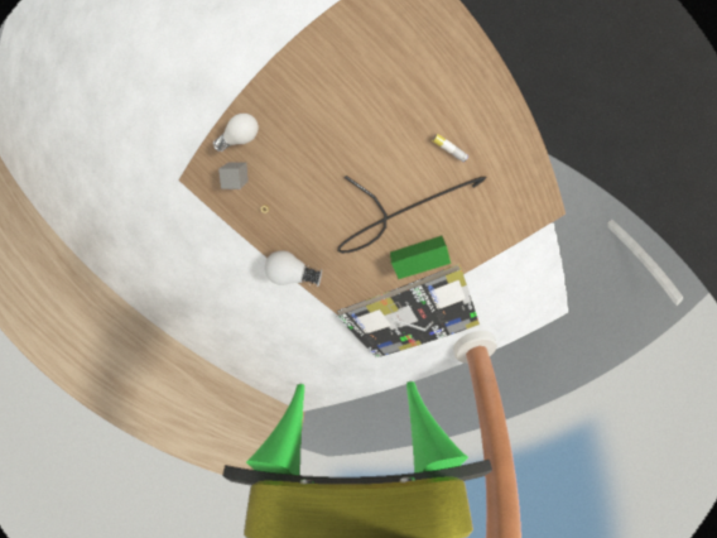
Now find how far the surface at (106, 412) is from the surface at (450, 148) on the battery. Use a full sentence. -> The 3D distance between the surface at (450, 148) on the battery and the surface at (106, 412) comes to 74.3 cm.
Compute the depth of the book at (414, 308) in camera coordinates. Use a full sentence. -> In camera coordinates, the book at (414, 308) has a depth of 41.2 cm.
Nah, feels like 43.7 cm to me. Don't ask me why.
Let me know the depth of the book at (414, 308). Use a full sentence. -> The scene depth at the book at (414, 308) is 41.2 cm.
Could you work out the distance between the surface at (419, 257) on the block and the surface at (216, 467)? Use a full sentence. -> The 3D distance between the surface at (419, 257) on the block and the surface at (216, 467) comes to 64.5 cm.
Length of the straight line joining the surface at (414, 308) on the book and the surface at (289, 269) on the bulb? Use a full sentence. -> As the crow flies, the surface at (414, 308) on the book to the surface at (289, 269) on the bulb is 20.2 cm.
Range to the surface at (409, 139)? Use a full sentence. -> The surface at (409, 139) sits 26.6 cm from the camera.
